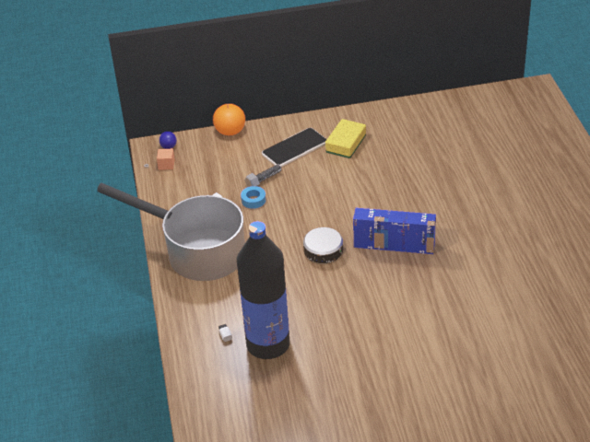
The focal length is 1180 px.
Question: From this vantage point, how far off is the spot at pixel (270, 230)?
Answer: Around 260 cm

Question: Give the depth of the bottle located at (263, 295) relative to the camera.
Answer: Around 220 cm

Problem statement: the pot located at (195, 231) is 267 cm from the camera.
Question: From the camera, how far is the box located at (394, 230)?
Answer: Around 256 cm

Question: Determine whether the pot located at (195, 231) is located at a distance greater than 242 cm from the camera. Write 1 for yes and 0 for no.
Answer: 1

